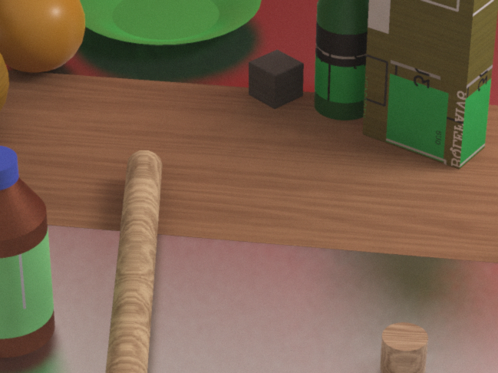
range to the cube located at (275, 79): 1.303 m
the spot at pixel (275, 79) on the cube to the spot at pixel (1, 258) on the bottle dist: 0.346 m
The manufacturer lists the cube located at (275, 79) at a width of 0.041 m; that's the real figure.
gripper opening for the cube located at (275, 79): 0.041 m
